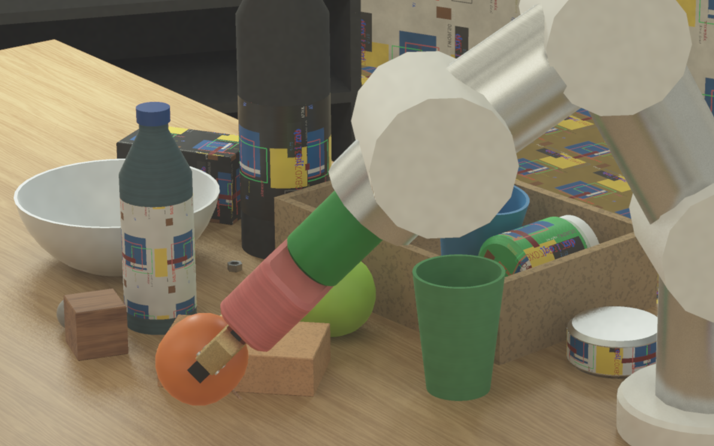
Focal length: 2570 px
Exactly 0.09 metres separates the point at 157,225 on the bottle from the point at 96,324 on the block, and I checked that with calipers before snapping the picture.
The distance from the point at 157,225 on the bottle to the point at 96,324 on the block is 0.09 metres.
